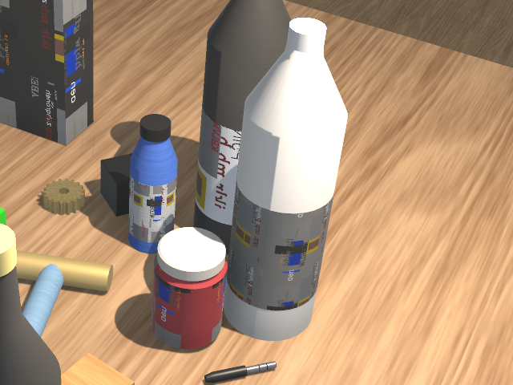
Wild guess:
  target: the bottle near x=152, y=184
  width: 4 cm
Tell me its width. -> 5 cm
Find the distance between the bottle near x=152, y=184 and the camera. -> 97 cm
